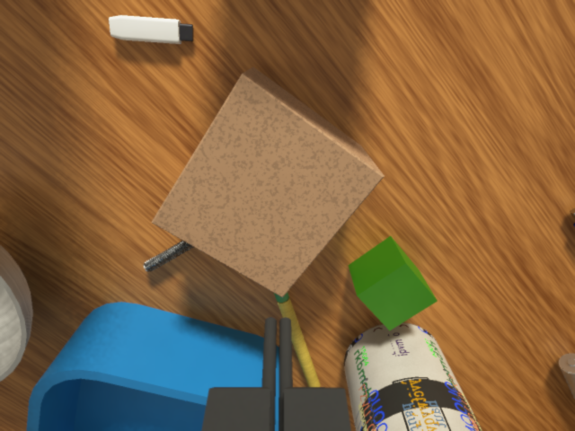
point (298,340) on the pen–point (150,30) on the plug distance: 8.7 in.
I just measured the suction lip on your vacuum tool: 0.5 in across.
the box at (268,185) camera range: 6.9 in.
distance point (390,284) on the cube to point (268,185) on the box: 4.1 in.
